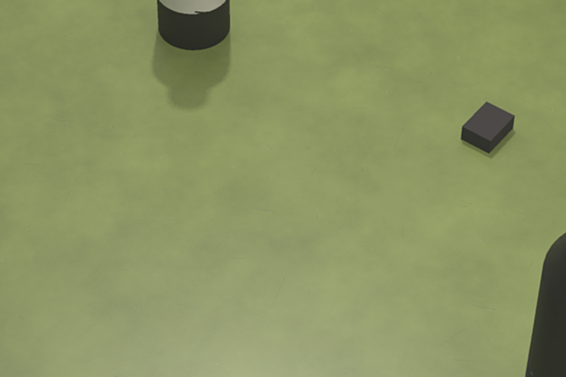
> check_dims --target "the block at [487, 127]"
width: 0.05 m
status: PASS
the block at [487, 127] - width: 0.05 m
